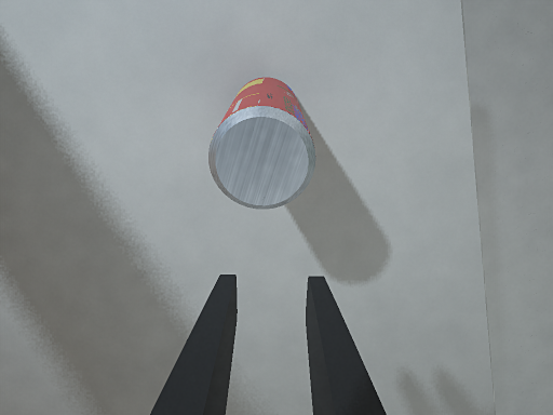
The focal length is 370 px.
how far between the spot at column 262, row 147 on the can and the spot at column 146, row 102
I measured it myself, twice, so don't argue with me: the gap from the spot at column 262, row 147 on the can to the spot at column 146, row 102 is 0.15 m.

0.15 m

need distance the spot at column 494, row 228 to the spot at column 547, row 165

0.236 m

